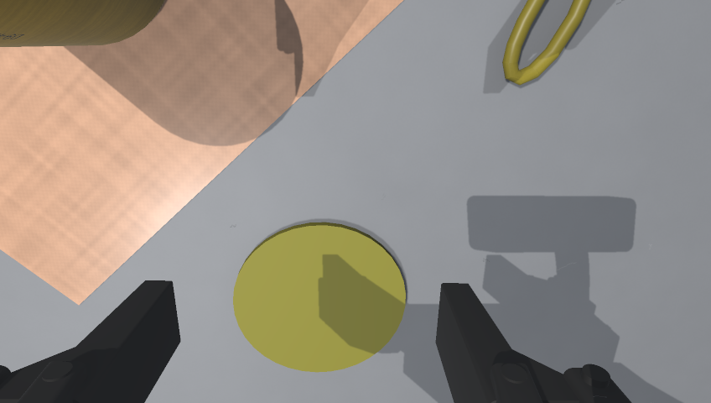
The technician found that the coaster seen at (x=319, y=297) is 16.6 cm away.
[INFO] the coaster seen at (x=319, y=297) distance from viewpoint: 16.6 cm
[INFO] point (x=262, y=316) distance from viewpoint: 16.7 cm
